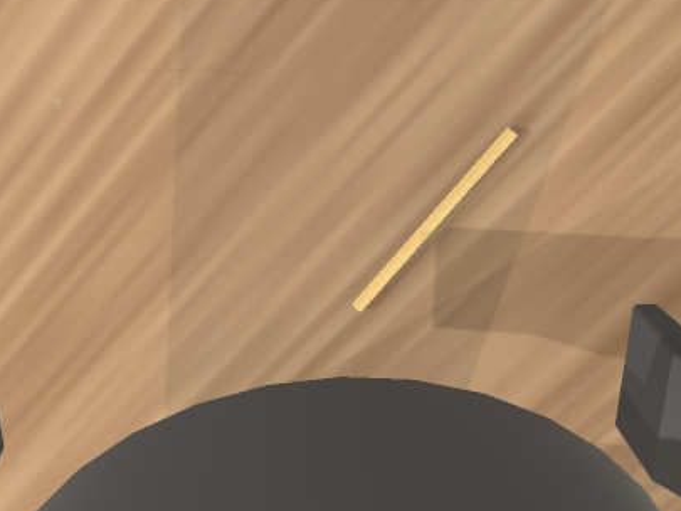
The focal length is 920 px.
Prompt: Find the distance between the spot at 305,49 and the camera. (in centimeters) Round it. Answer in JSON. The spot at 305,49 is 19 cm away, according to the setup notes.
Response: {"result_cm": 19}

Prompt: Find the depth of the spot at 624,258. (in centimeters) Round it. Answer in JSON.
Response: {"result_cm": 21}

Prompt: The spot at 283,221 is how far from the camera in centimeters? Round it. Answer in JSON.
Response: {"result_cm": 20}

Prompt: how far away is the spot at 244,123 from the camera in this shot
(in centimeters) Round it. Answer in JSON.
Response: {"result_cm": 19}

